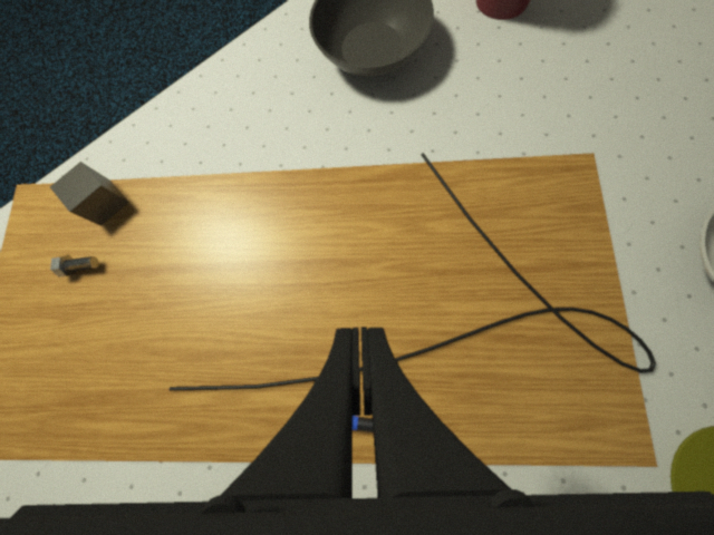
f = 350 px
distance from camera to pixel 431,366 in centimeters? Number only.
29.2
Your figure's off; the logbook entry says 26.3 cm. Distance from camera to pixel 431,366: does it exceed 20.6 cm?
Yes
